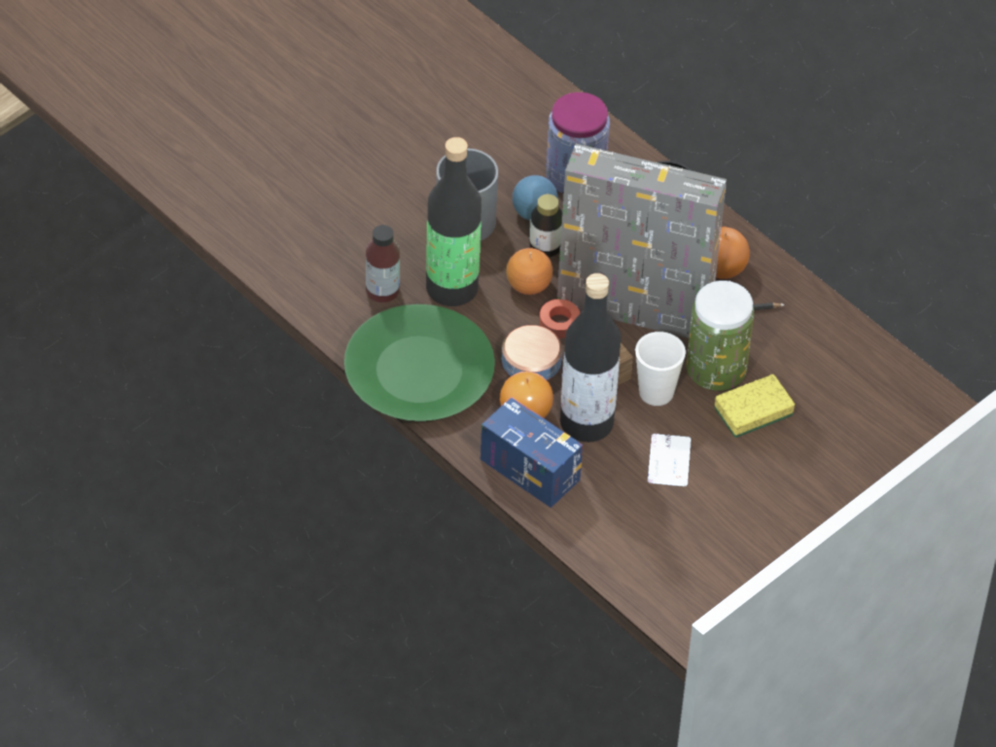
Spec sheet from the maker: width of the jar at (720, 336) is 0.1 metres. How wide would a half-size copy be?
0.05 metres
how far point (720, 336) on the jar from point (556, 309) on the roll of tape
0.34 metres
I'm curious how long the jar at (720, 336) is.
0.19 metres
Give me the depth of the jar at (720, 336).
6.15 metres
